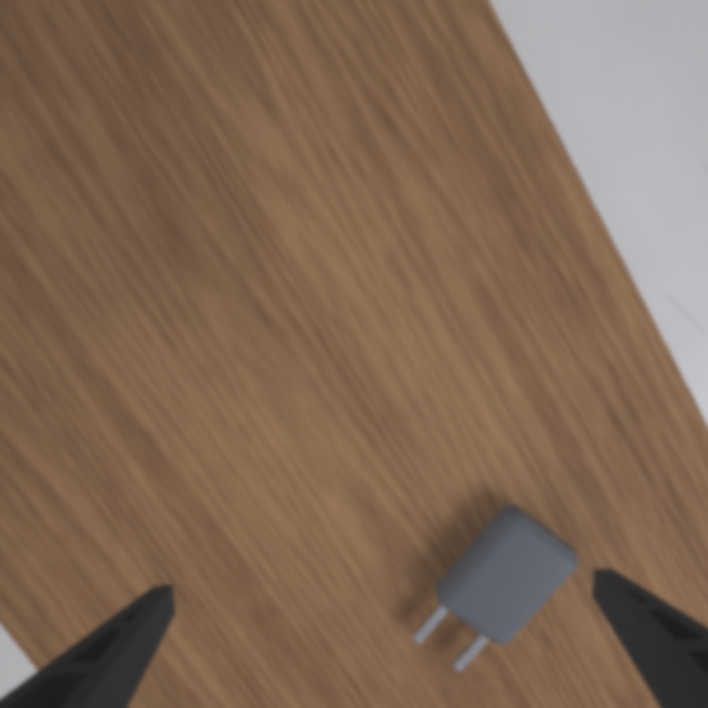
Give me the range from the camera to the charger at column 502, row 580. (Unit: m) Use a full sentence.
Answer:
The camera is separated from the charger at column 502, row 580 by 0.22 metres.
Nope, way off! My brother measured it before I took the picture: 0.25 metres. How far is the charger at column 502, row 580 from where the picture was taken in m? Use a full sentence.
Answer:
The depth of the charger at column 502, row 580 is 0.25 metres.
